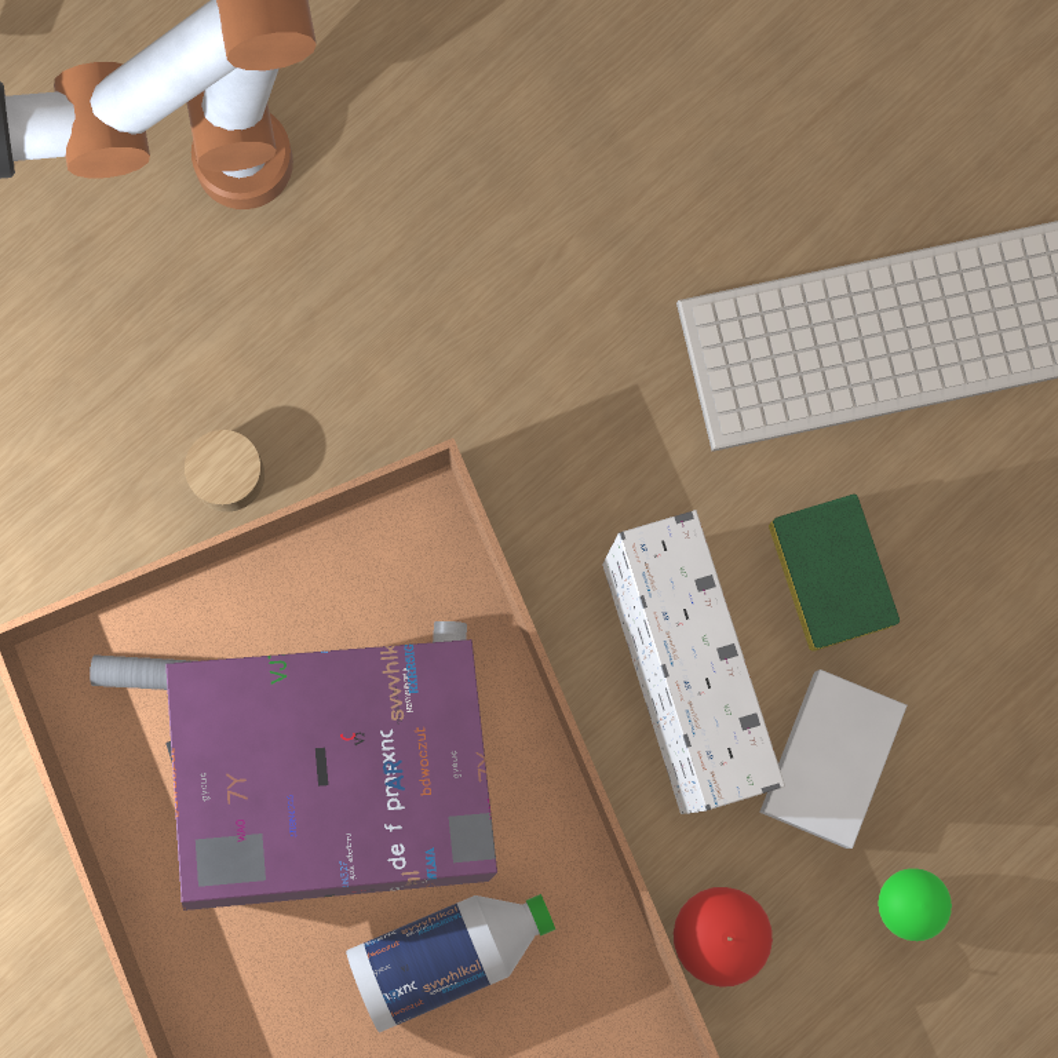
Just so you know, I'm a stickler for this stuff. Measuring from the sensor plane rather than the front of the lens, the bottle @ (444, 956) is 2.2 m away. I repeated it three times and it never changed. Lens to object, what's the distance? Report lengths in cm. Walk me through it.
Distance ≈ 220.0 cm (your figure)
Answer: 220.0 cm
